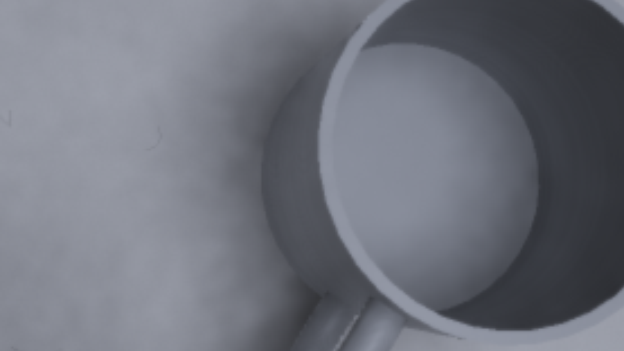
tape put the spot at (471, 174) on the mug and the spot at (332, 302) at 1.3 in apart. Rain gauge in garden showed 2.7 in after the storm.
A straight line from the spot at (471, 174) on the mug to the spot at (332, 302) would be 1.3 in long.
